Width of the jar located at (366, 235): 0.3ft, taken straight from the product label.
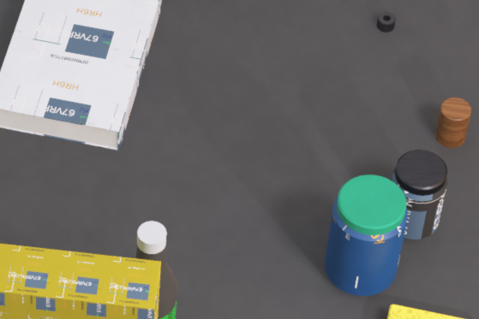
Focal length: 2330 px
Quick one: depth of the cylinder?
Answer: 10.1ft
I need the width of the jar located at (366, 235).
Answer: 0.3ft
